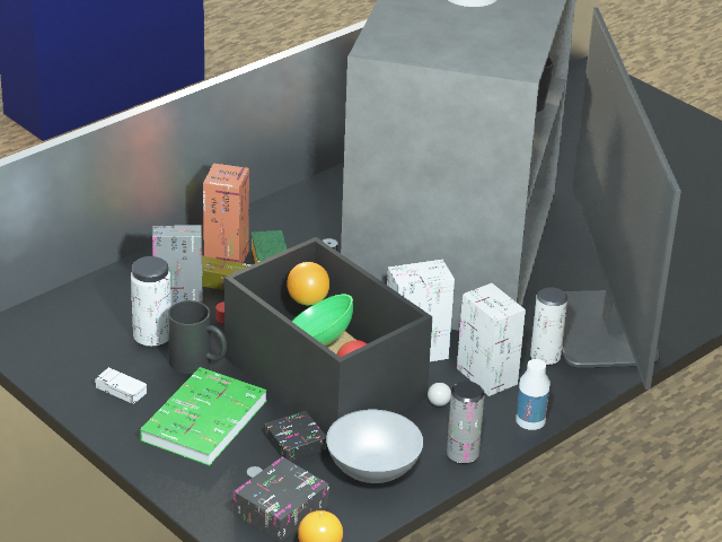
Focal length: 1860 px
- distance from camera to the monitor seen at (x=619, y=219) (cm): 315
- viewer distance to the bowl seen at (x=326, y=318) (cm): 316
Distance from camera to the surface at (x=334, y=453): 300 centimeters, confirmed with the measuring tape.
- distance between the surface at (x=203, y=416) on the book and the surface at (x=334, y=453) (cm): 24
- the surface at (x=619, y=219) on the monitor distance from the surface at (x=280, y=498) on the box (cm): 78
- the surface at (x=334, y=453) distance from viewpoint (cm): 300
